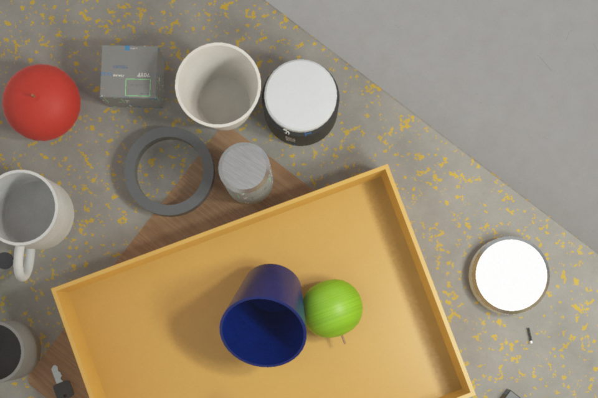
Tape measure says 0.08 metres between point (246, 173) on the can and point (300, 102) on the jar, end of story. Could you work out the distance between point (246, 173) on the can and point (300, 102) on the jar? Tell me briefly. It's 0.08 metres.
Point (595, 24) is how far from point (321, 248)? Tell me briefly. 0.7 metres
